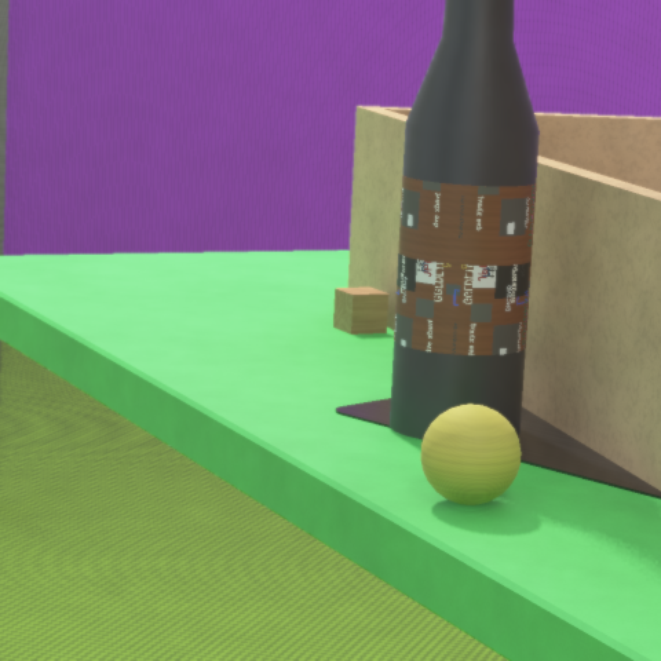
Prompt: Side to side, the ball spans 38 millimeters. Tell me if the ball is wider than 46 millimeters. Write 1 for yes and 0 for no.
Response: 0

